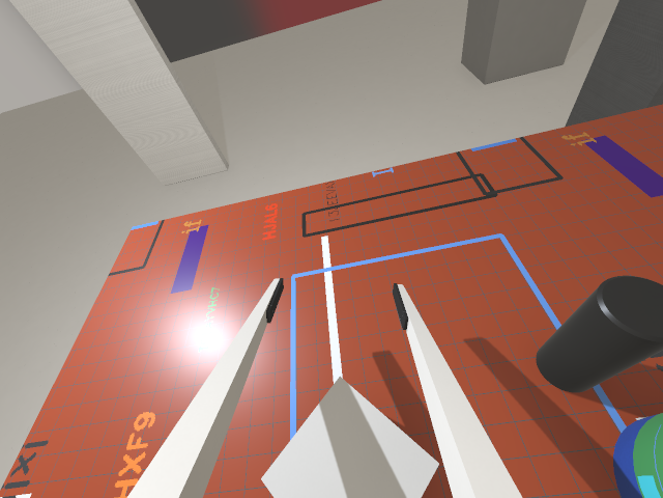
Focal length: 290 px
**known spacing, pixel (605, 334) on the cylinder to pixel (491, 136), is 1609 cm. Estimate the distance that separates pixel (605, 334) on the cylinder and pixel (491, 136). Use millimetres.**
That 1609 cm doesn't fit this picture. I'd estimate 1609 millimeters.

